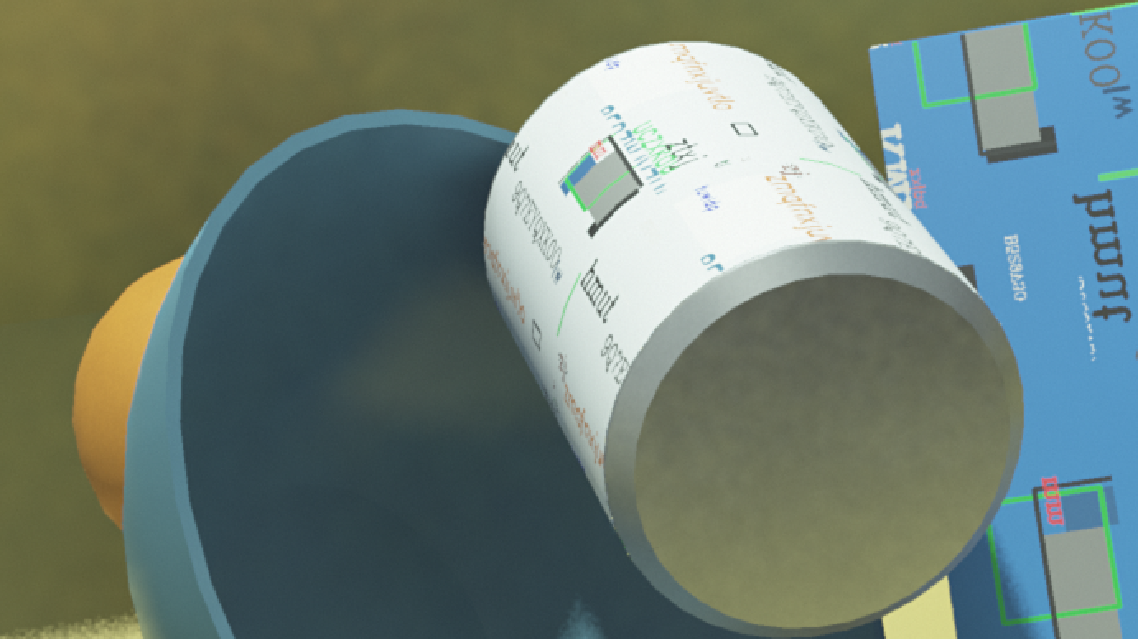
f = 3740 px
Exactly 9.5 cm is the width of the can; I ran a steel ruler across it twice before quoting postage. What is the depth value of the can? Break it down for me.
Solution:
Physical size = 9.5 cm (given)
Edges: (565, 432), (931, 239)
Size in the image = sqrt((931 - 565)^2 + (432 - 239)^2) = 414 px
Distance = focal length * physical size / size in the image = 3740 * 9.5 / 414 = 85.8 cm
